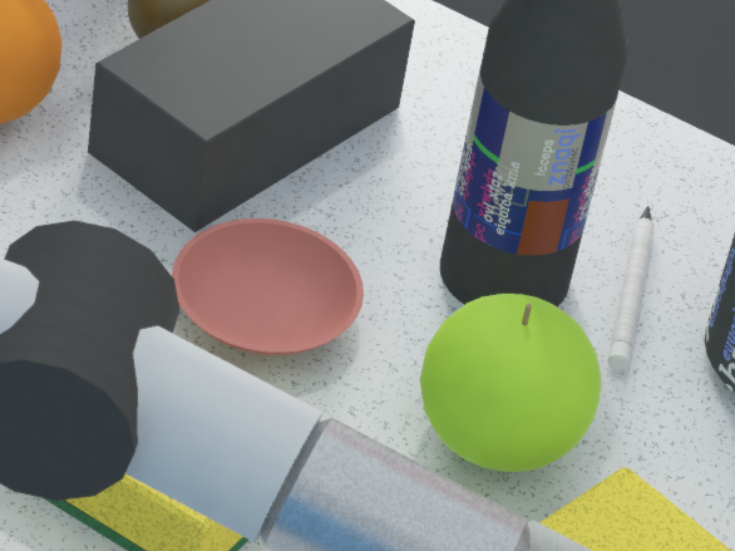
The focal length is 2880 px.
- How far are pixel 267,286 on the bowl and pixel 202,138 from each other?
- Roughly 7.2 cm.
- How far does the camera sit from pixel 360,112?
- Roughly 136.2 cm.
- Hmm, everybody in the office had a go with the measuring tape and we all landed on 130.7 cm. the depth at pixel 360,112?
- 130.7 cm.
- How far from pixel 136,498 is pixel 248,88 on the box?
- Roughly 22.8 cm.
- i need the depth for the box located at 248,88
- Roughly 124.7 cm.
